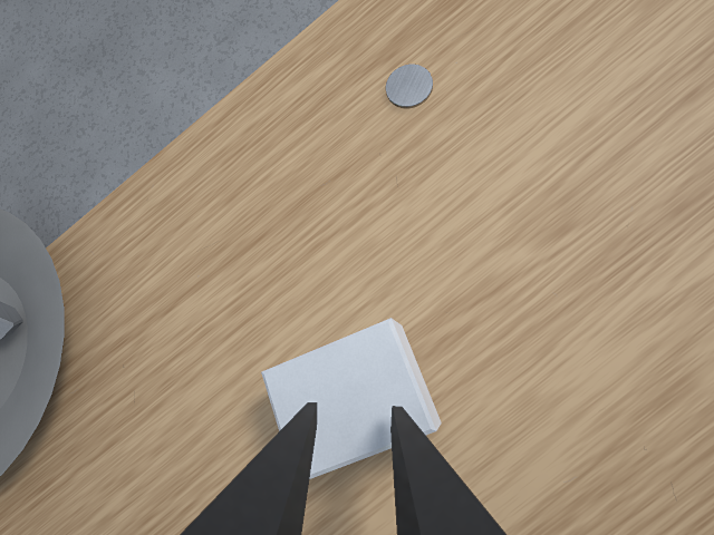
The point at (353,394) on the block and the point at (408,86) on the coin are 13.7 centimetres apart.
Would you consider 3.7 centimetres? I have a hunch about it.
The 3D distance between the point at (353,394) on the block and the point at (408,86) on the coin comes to 13.7 centimetres.
